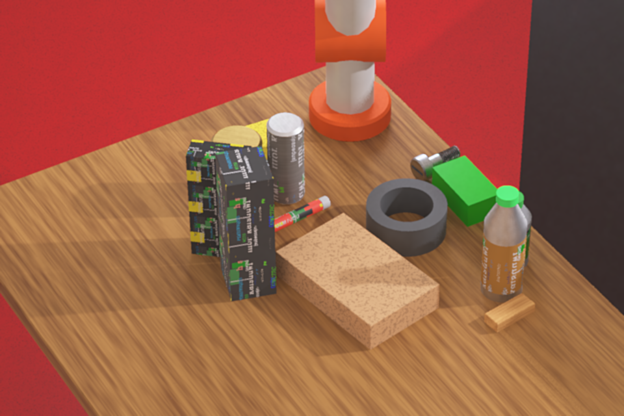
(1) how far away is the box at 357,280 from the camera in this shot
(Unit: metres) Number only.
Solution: 2.97
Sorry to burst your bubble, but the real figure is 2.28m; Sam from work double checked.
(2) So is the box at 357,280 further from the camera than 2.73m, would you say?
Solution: no
